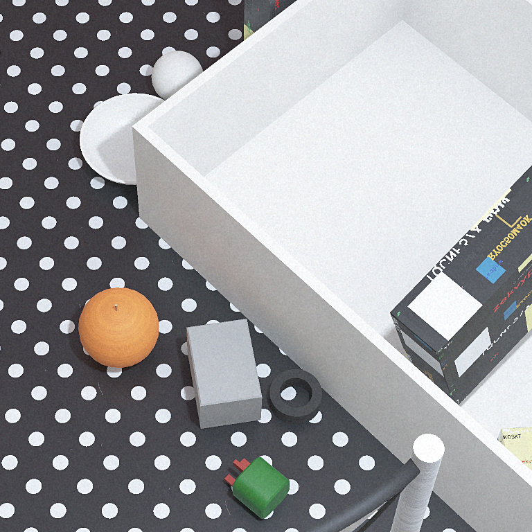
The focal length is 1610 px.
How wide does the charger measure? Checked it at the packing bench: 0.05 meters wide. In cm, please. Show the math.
Physical size ≈ 5.0 cm (from the question)
No estimate is needed, so the answer is 5.0 cm.
